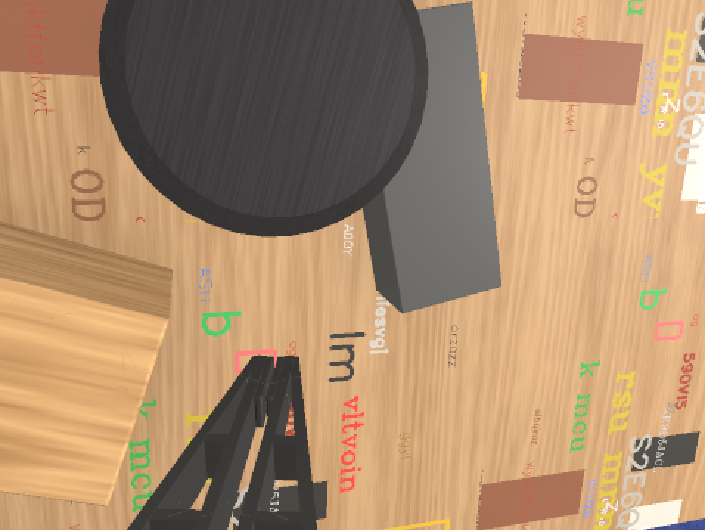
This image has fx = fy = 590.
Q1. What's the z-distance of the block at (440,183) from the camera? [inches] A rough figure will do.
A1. 8

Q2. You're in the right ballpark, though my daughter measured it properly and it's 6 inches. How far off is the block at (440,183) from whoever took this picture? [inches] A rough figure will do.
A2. 6

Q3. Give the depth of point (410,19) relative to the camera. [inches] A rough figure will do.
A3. 3

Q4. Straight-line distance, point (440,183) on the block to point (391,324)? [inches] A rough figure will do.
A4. 2

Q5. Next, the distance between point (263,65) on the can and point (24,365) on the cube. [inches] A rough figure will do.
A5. 3

